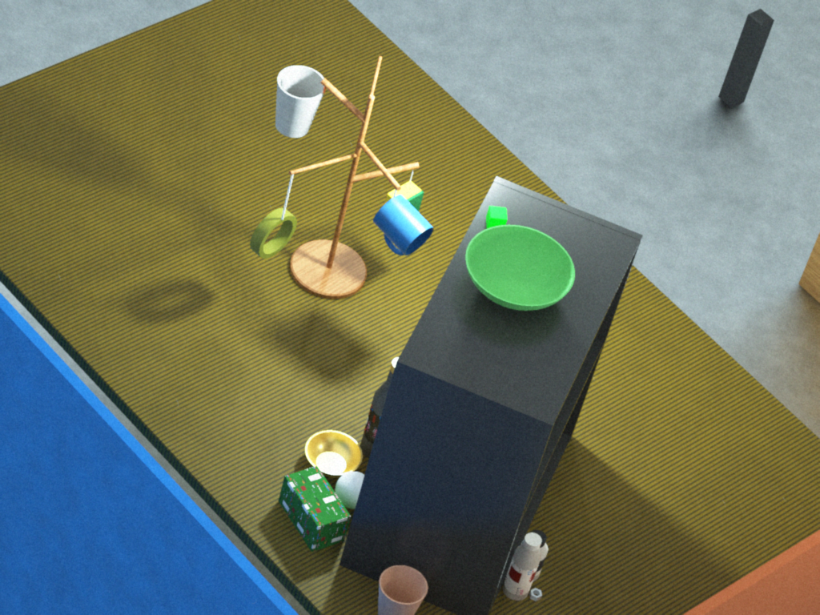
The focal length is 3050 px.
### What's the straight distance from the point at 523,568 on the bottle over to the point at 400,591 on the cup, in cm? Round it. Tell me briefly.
I get 22 centimeters.

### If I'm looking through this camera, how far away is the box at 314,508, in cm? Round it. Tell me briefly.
Around 531 centimeters.

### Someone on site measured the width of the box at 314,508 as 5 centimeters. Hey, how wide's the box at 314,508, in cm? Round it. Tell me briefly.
The answer is 5 centimeters.

